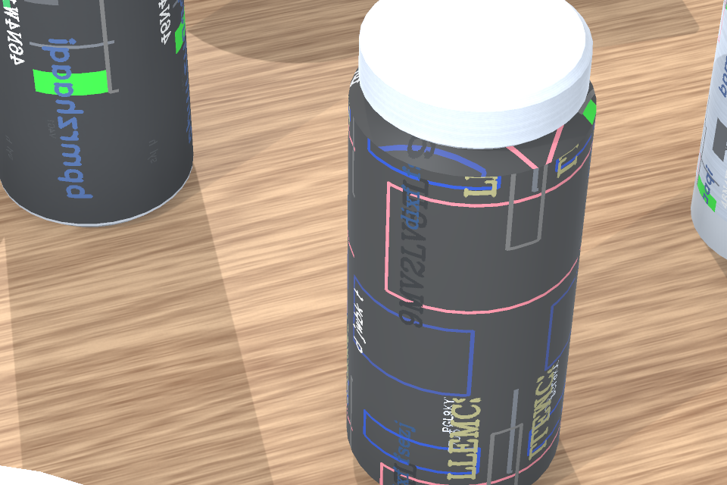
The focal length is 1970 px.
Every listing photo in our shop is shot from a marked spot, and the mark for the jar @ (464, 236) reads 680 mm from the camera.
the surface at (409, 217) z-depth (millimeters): 682
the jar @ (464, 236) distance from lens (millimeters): 680
